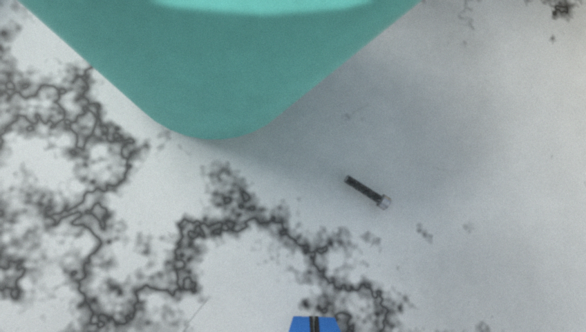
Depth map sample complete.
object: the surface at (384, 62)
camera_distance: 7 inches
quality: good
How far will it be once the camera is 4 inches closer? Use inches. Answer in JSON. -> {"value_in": 3}
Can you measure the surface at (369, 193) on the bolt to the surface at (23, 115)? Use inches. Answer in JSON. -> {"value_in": 5}
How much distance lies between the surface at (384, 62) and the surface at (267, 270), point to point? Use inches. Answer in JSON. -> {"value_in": 3.9}
